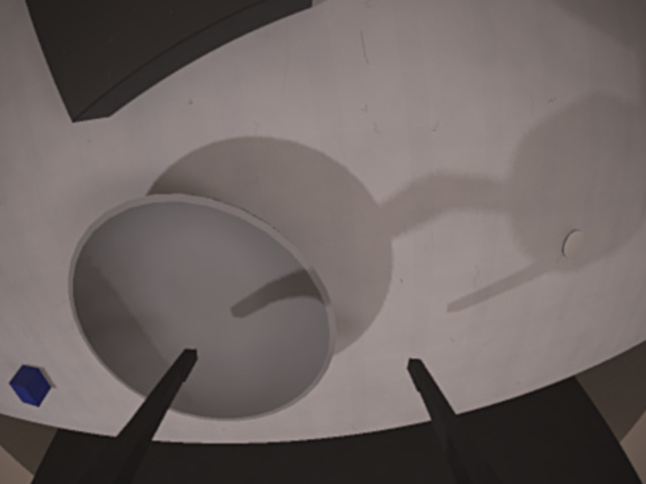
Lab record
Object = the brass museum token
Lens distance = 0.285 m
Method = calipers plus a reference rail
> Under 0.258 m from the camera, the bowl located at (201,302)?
Yes.
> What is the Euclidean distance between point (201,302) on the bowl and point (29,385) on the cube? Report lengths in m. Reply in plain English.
Straight-line distance, point (201,302) on the bowl to point (29,385) on the cube: 0.207 m.
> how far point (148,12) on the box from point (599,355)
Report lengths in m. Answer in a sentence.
As the crow flies, point (148,12) on the box to point (599,355) is 0.421 m.
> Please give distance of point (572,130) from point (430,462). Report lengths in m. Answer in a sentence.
In the real scene, point (572,130) and point (430,462) are separated by 0.592 m, point to point.
